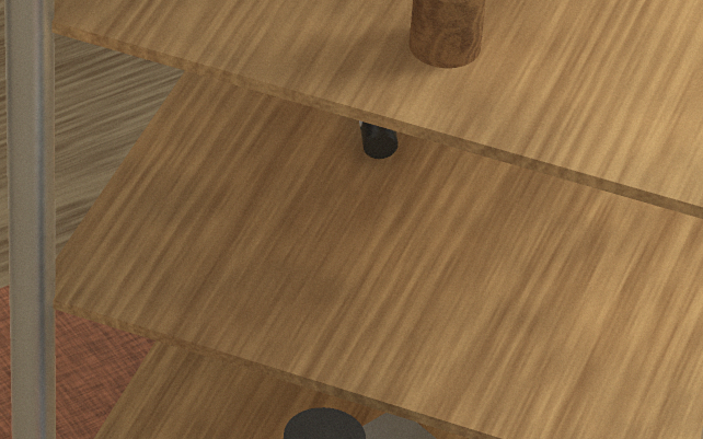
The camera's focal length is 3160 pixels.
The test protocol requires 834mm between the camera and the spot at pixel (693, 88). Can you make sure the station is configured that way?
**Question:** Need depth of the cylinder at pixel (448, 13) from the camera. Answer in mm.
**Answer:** about 1113mm

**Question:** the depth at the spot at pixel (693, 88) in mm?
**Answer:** about 1129mm

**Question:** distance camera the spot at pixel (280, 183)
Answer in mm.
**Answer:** about 1286mm

